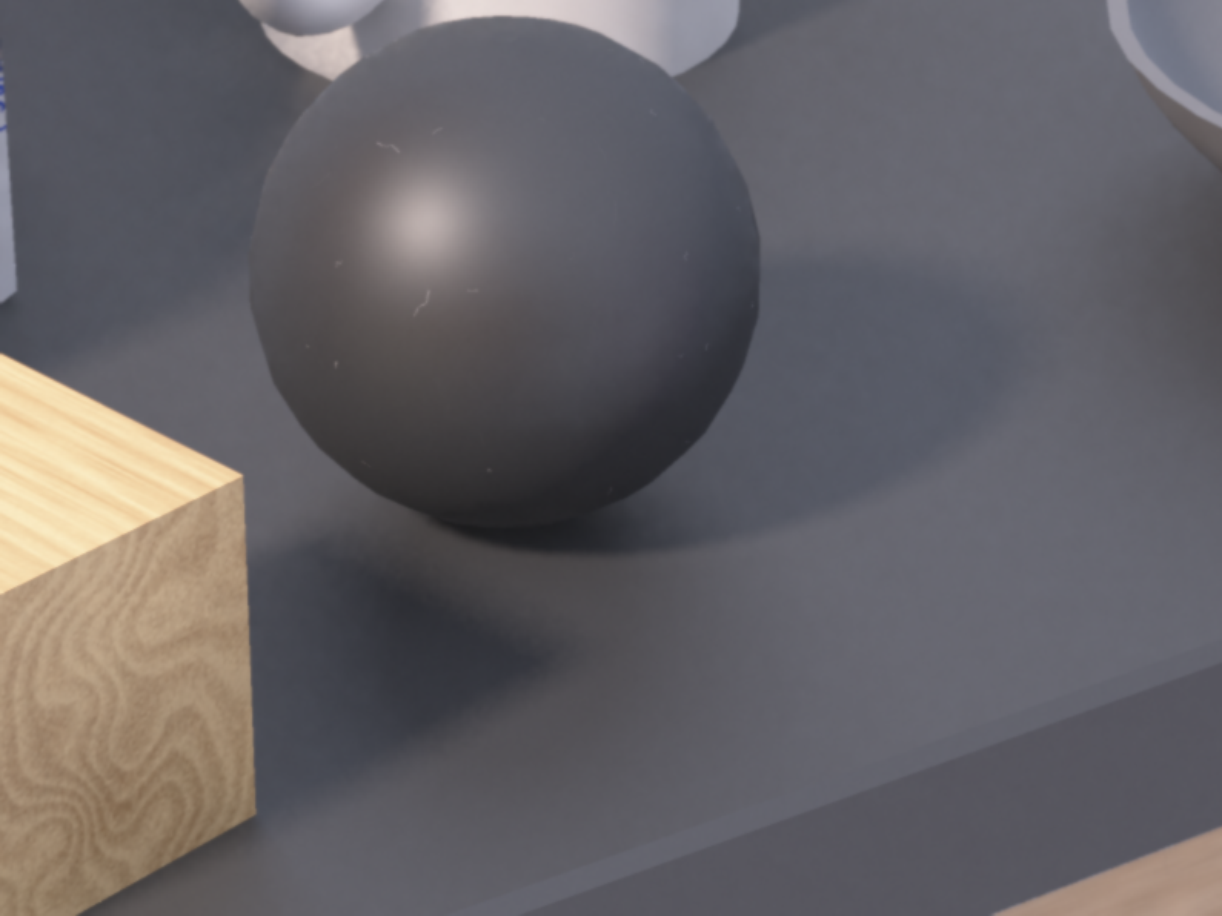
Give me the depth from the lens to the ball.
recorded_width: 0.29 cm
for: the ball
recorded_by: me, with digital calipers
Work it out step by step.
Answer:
0.29 cm can't be right, so I'll go by the picture.
Real span ~ 6.5 cm
Edge pixels: (249, 272), (758, 272)
Span in the image = 758 - 249 = 509 px
Focal length ~ 4380 px
Depth = focal length * real span / span in the image = 4380 * 6.5 / 509 = 55.9 cm
